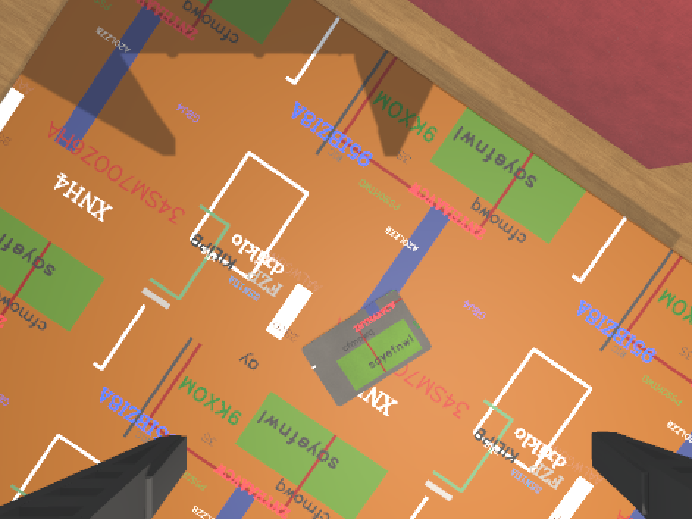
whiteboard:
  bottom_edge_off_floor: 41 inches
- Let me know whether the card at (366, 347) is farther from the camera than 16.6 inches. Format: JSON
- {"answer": false}
